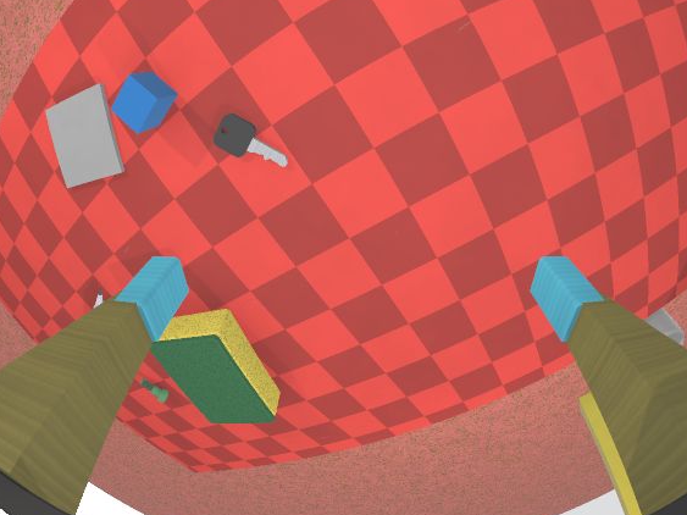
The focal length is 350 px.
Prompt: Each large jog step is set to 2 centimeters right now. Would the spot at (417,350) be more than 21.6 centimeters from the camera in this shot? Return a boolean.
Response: true

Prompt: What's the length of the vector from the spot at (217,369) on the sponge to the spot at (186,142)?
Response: 16.8 centimeters

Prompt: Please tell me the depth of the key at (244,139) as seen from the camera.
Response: 19 centimeters

